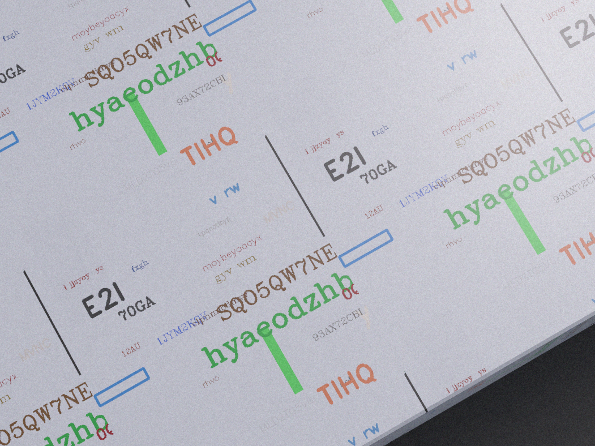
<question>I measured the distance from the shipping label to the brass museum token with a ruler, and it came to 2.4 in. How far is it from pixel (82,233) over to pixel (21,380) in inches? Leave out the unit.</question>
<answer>1.4</answer>
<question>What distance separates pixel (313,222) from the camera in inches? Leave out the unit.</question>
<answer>14.4</answer>
